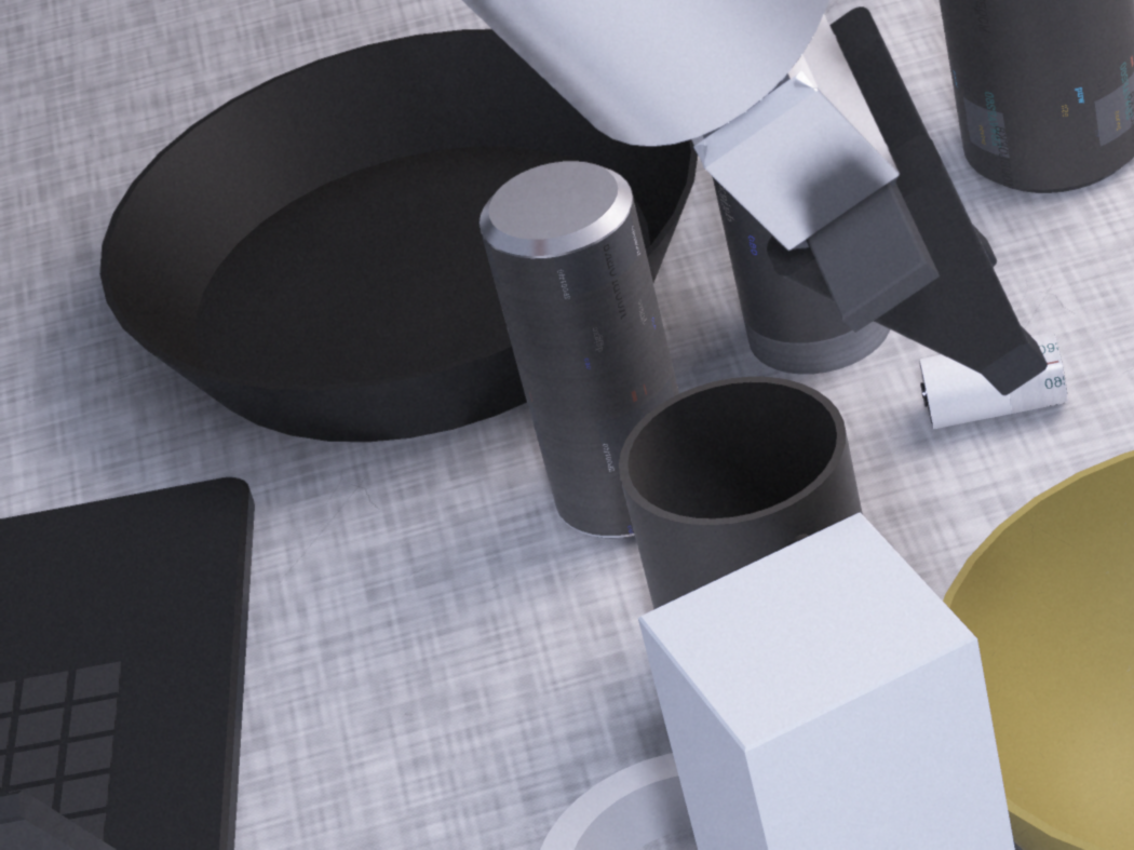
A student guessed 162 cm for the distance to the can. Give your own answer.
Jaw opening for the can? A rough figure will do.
around 5 cm
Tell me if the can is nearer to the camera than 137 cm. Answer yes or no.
yes
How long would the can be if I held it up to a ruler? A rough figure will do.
around 14 cm
